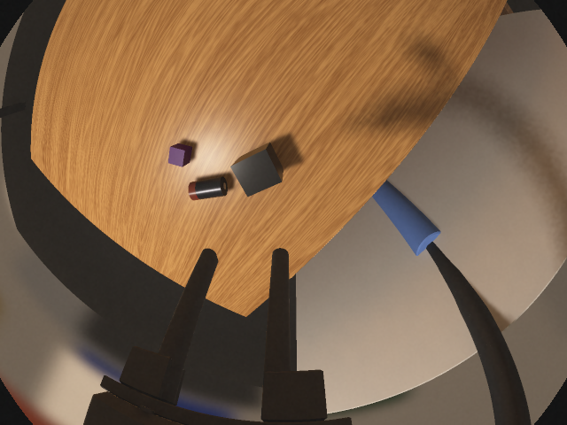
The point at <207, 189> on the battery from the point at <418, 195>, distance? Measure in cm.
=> 51.4 cm
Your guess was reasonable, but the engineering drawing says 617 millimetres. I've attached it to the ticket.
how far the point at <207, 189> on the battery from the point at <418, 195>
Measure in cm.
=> 61.7 cm
